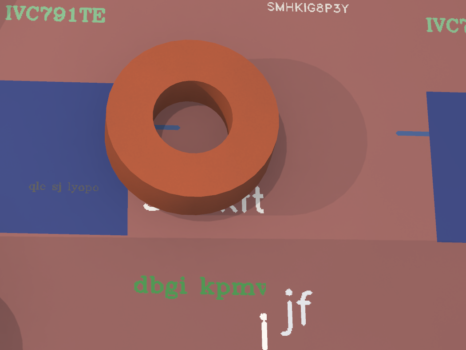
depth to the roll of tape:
662 mm
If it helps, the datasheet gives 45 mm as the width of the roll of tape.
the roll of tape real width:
45 mm
